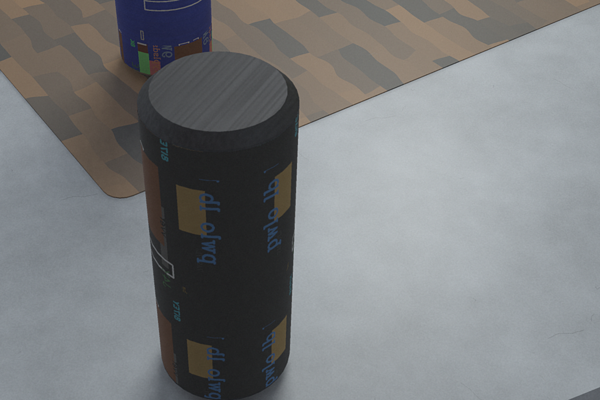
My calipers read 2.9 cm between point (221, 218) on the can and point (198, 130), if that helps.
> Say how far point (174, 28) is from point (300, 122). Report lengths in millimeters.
74 millimeters
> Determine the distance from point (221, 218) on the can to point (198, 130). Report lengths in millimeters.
29 millimeters
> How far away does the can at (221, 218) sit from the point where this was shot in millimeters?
274 millimeters
